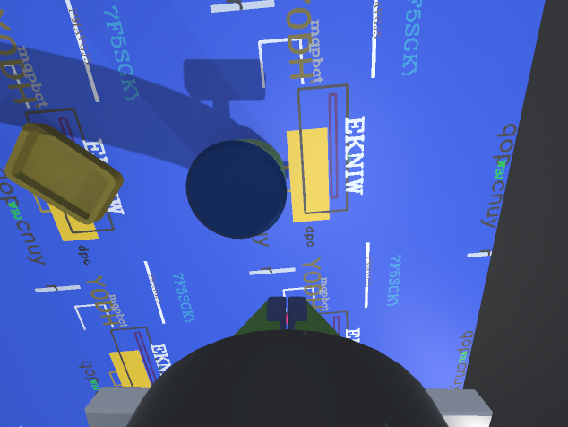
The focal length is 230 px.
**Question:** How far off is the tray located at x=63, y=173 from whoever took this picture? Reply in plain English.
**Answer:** The depth of the tray located at x=63, y=173 is 10.5 inches.

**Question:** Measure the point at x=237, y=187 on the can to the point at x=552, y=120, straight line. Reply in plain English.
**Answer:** Going straight from the point at x=237, y=187 on the can to the point at x=552, y=120 covers 56.5 inches.

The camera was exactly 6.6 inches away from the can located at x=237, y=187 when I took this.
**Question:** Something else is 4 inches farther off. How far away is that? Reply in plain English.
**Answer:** That comes to 10.6 inches.

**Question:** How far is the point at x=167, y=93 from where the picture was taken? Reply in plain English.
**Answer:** The distance between the lens and the point at x=167, y=93 is 9.7 inches.

